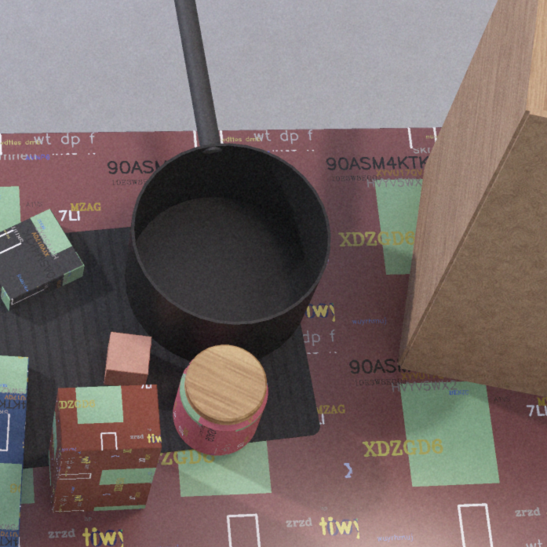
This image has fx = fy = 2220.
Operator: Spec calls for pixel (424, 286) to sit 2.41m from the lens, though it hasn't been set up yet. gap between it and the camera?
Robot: 2.21m
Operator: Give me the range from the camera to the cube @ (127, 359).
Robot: 2.21m
